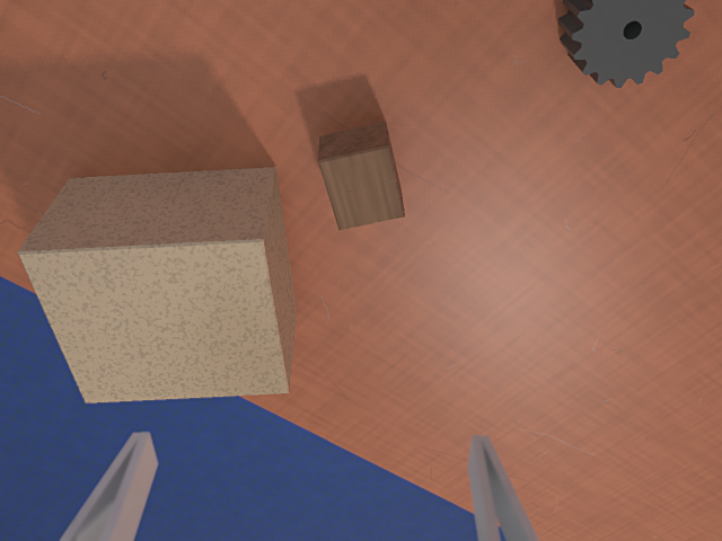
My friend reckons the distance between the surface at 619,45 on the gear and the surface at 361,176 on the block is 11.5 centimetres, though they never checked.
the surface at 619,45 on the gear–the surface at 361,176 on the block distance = 10.5 centimetres.
